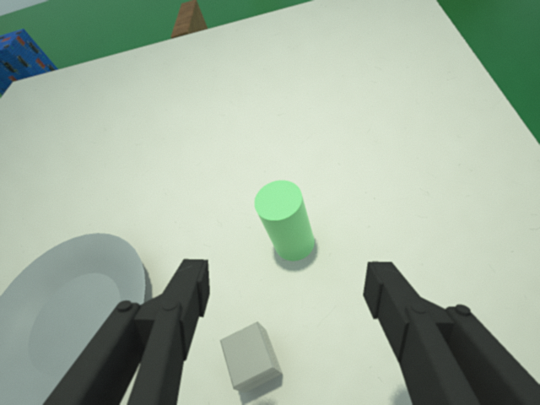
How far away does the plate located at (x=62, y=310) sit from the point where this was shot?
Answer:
around 12.3 inches
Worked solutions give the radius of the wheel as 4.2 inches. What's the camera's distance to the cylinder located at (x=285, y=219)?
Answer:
around 9.2 inches
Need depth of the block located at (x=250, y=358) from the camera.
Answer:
around 8.8 inches
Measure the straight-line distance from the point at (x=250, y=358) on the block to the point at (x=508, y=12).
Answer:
around 92.9 inches
